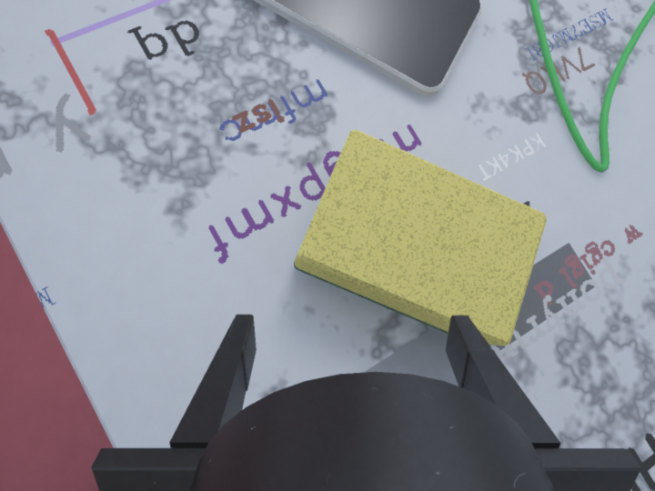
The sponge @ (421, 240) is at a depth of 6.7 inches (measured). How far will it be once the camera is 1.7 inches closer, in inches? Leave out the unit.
5
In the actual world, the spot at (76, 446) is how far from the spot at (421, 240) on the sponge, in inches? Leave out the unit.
31.2
